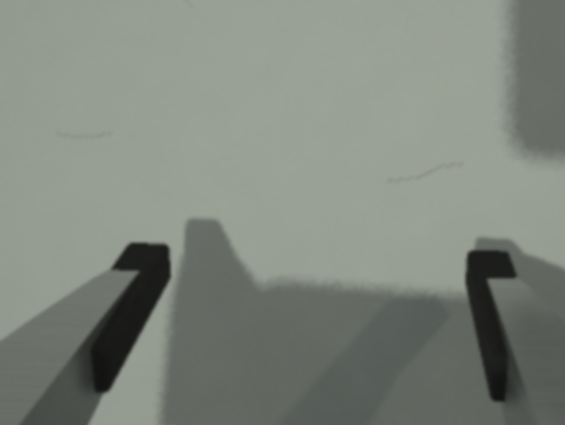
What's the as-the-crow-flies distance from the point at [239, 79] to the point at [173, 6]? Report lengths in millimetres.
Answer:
~24mm
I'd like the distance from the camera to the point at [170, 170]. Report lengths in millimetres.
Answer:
~174mm
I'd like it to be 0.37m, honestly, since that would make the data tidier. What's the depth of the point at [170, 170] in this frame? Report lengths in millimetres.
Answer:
~174mm
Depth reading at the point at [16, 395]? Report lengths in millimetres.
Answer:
~99mm
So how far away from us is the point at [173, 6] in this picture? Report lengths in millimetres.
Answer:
~173mm
